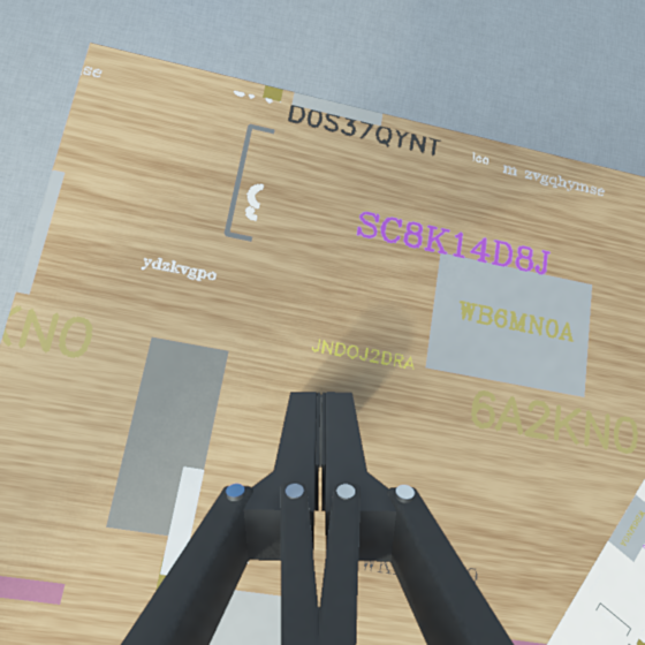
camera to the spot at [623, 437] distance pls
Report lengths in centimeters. around 29.1cm
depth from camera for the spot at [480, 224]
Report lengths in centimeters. around 30.1cm
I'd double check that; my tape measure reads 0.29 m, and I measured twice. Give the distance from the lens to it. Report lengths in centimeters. 29cm
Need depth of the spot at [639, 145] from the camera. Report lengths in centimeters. around 135.6cm
